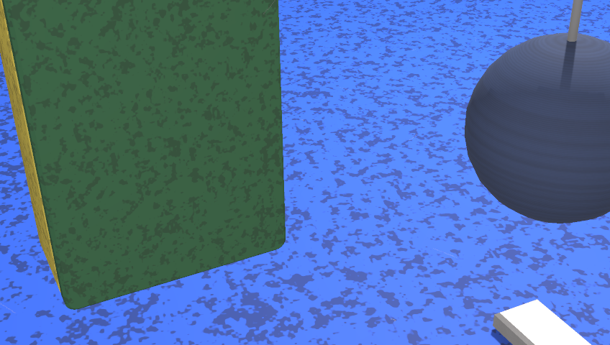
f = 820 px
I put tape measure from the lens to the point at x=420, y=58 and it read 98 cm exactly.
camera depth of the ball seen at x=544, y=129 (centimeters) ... 31.2
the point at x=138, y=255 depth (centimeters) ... 27.8
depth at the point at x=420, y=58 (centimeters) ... 98
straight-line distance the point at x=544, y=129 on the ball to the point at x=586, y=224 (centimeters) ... 37.8
